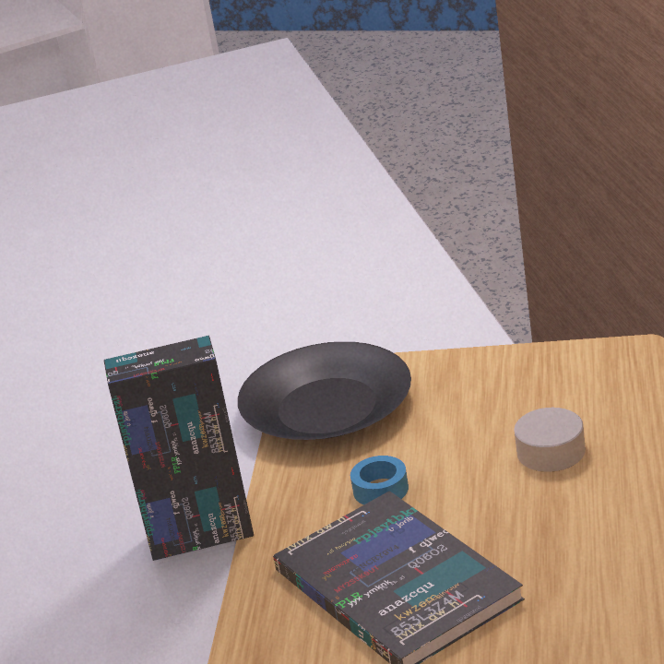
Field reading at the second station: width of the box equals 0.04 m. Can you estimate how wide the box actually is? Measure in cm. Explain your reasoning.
Real size = 4.0 cm (as stated)
There's nothing to calculate: the width is 4.0 cm.
